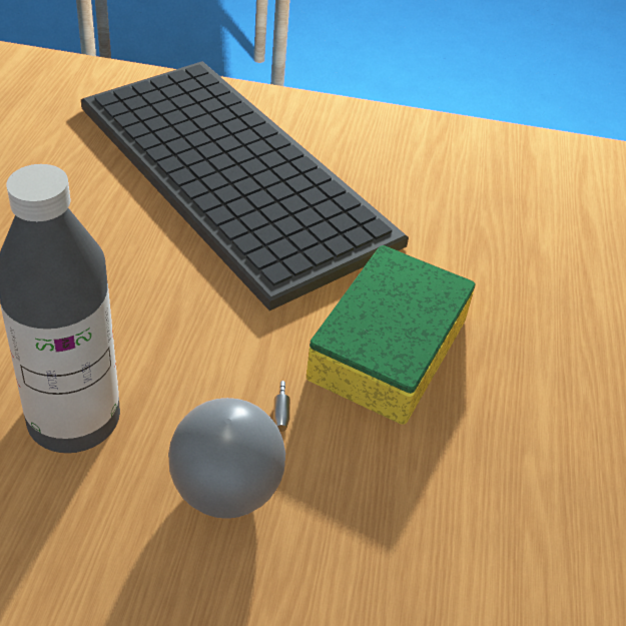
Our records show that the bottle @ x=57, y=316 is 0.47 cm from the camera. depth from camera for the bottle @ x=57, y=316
That 0.47 cm doesn't fit this picture. I'd estimate 0.469 meters.
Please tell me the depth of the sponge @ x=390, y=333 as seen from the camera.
0.594 meters
